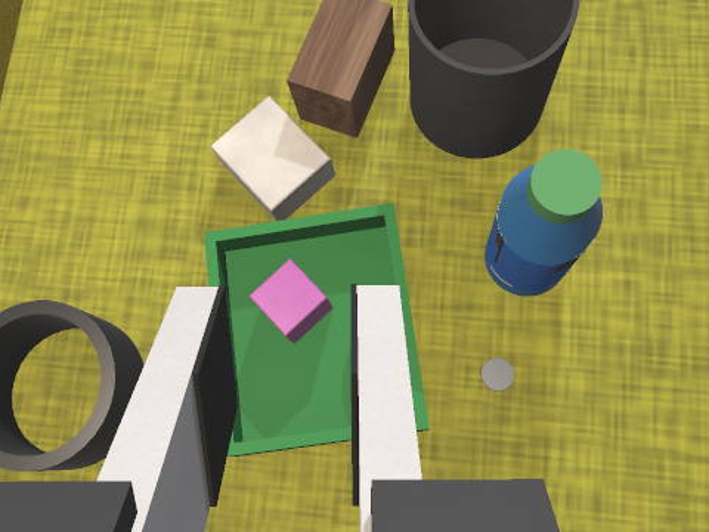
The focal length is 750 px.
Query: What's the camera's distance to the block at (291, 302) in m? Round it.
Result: Approx. 0.41 m.
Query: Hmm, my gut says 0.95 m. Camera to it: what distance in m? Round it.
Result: Approx. 0.41 m.
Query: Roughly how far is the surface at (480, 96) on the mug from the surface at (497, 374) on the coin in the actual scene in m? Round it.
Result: Approx. 0.15 m.
